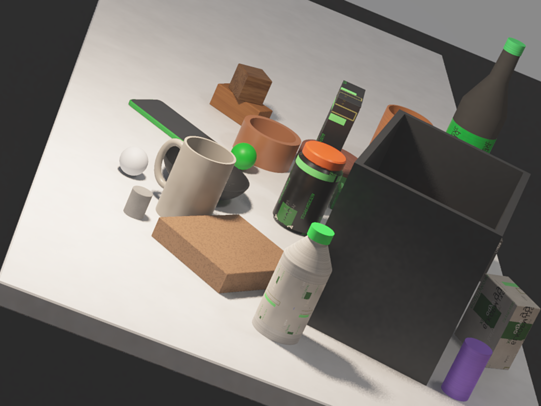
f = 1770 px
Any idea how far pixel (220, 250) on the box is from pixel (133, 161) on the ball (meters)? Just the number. 0.23
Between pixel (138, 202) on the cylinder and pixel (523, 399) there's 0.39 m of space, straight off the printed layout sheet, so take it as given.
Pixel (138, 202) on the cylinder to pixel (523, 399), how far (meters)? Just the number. 0.39
